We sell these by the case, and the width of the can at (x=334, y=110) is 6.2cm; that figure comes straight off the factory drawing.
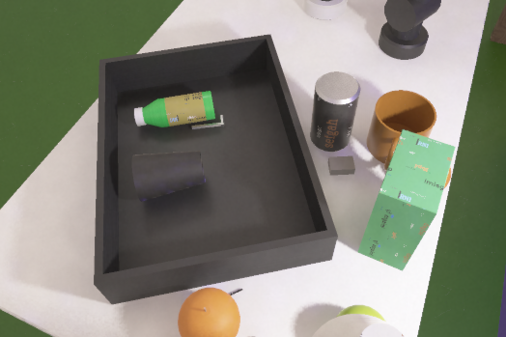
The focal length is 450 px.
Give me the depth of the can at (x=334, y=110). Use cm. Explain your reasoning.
Actual size ≈ 6.2 cm (as stated)
Edges: (313, 109), (355, 114)
Size in the image = √((355 - 313)² + (114 - 109)²) = 42 px
Distance = focal length · actual size / size in the image = 450 · 6.2 / 42 = 66.4 cm
